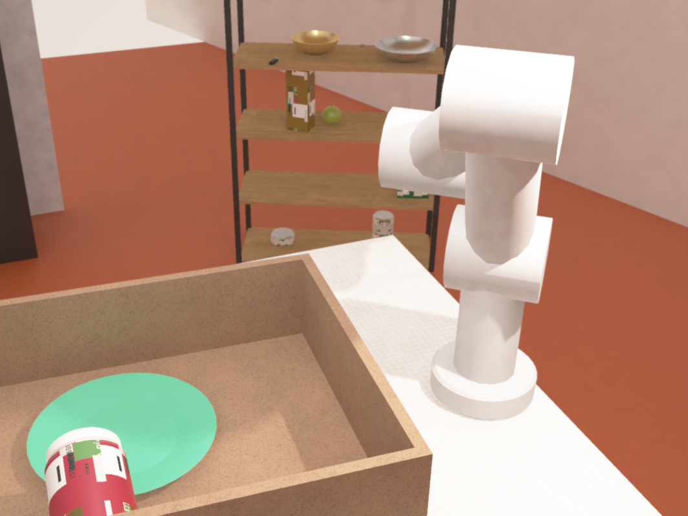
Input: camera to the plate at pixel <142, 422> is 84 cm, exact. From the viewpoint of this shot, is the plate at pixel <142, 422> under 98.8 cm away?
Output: yes
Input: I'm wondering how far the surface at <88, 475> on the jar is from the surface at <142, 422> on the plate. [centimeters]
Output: 16.3
